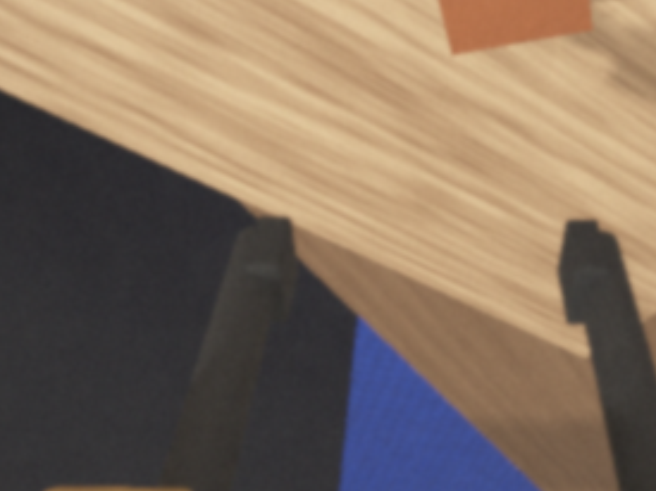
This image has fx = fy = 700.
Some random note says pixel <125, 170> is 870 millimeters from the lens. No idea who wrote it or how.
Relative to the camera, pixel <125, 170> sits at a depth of 788 millimeters.
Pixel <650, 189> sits 348 millimeters from the camera.
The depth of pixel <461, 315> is 447 millimeters.
